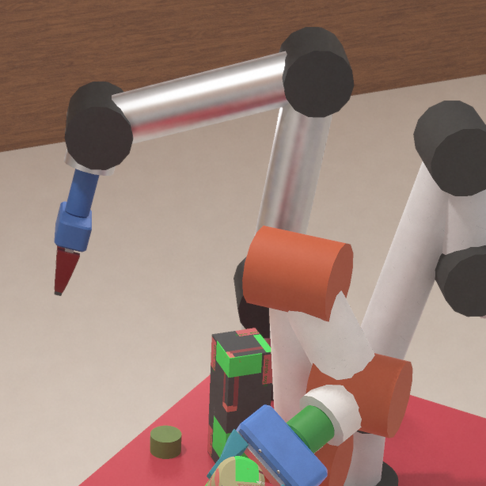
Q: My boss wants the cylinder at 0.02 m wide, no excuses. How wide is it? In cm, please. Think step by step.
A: Depth ~ 235.3 cm
Edges: (150, 442), (180, 442)
Size in the image = 180 - 150 = 30 px
Focal length ~ 1500 px
True size = depth * size in the image / focal length = 235.3 * 30 / 1500 = 4.7 cm
